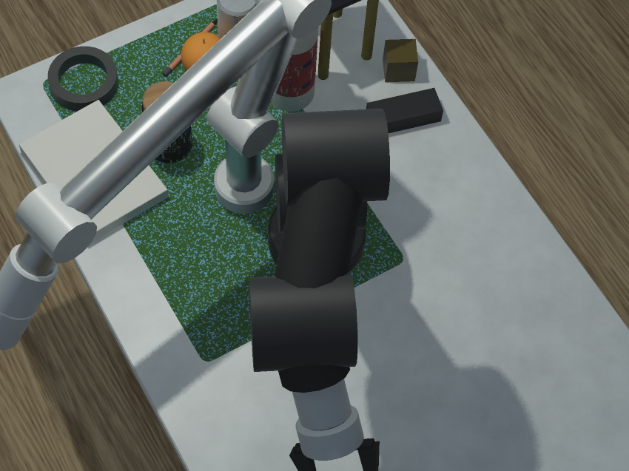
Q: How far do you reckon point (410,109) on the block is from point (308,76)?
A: It's about 0.17 m.
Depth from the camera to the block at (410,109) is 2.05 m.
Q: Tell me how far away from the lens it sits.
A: That's 2.05 m.
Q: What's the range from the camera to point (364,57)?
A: Depth: 2.12 m.
